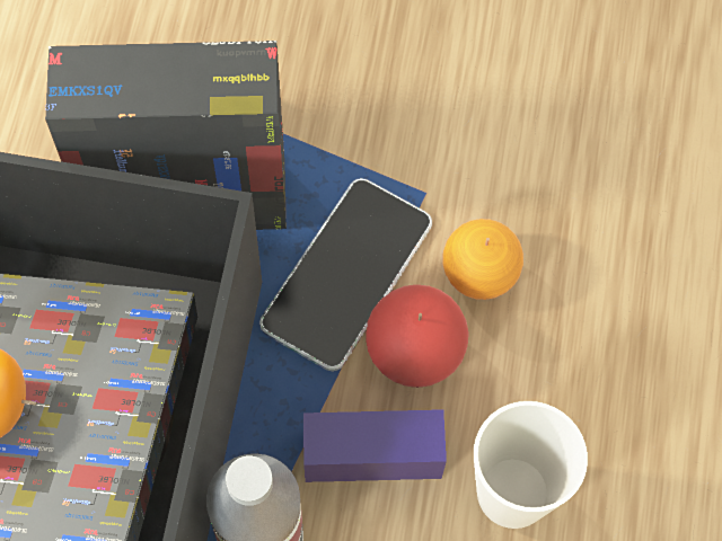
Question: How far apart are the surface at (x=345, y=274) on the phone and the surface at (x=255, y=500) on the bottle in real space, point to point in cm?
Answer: 29.8

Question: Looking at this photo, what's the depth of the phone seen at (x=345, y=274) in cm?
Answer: 120.6

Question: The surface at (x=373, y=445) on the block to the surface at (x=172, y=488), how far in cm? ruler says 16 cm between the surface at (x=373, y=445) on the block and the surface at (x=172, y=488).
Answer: 16

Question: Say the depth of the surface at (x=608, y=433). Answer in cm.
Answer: 113.8

